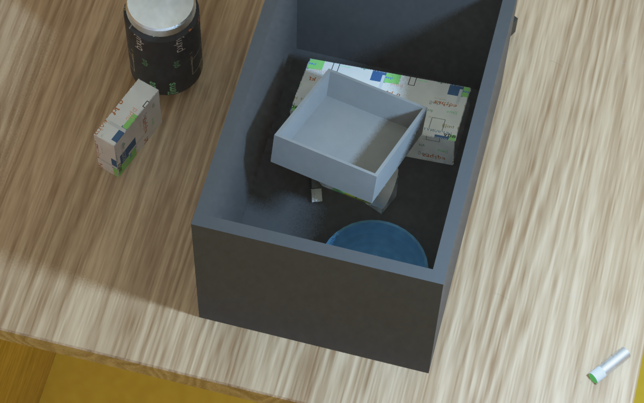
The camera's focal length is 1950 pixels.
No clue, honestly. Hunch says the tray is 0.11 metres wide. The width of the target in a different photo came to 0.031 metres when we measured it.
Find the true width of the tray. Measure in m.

approximately 0.13 metres

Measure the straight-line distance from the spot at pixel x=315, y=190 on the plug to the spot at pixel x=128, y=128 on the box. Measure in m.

approximately 0.22 metres

